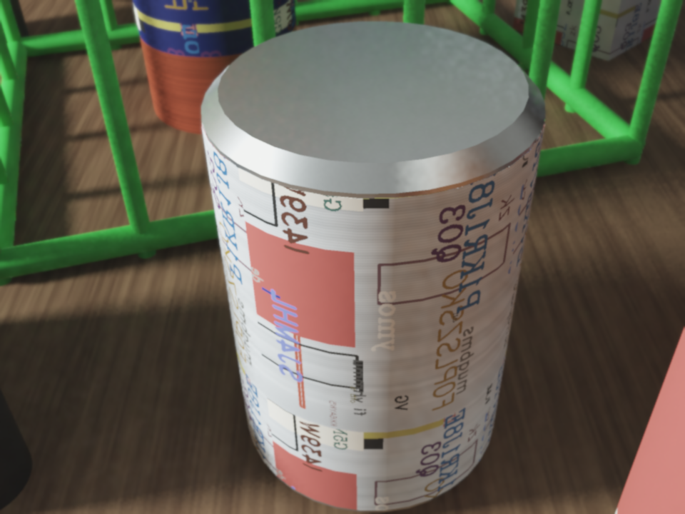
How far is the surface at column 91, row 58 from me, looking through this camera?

239 millimeters.

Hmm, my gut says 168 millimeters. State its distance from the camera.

239 millimeters.

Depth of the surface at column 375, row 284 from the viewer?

148 millimeters.

